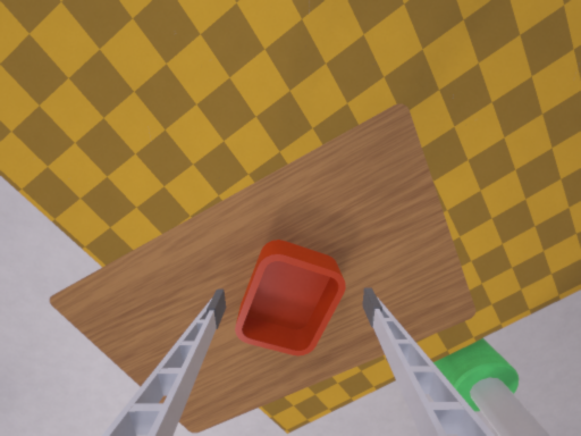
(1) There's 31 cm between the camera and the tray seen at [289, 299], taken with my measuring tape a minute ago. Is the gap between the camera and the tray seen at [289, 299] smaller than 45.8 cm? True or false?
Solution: true
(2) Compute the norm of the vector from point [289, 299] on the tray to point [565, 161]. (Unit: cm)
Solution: 36.2 cm
